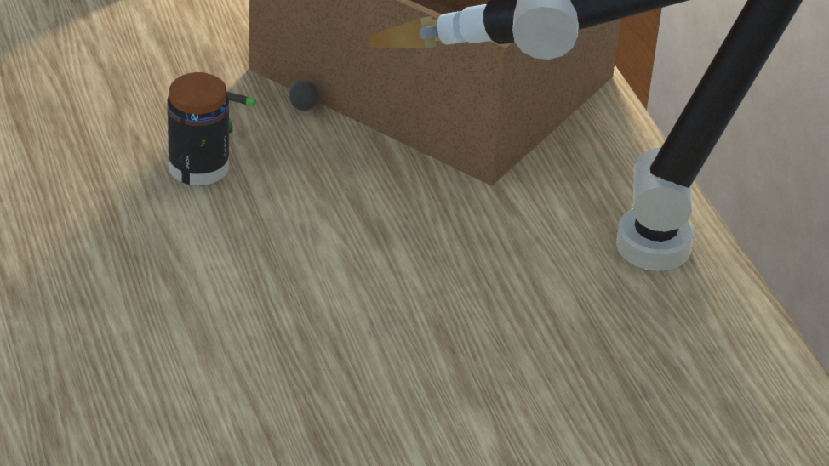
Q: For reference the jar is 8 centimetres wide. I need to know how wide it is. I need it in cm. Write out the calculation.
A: Real size ~ 8.0 cm (as stated)
Answer: 8.0 cm
